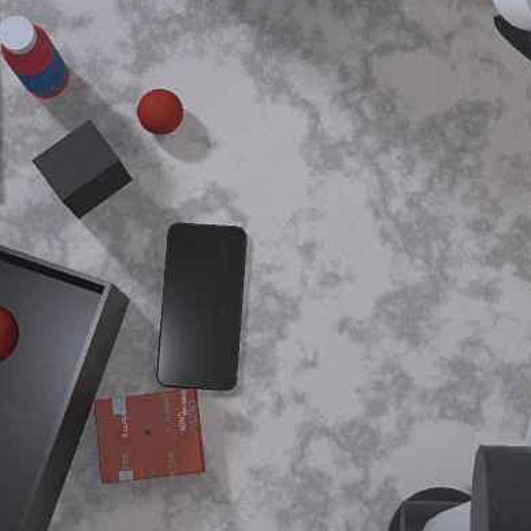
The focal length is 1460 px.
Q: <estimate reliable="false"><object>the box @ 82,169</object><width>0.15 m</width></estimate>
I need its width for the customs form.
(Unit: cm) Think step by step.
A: Distance ≈ 128.2 cm
Endpoints: (53, 190), (111, 149)
Span in the image = sqrt((111 - 53)^2 + (190 - 149)^2) = 71 px
True span = distance * span in the image / focal length = 128.2 * 71 / 1460 = 6.2 cm
